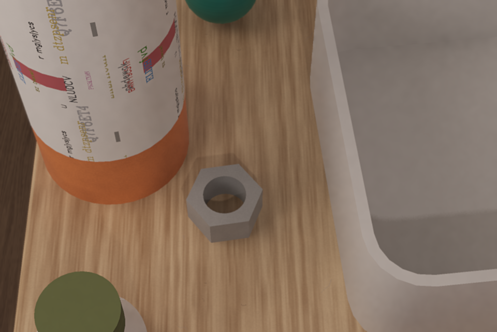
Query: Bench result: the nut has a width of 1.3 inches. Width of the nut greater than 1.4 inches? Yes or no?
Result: no
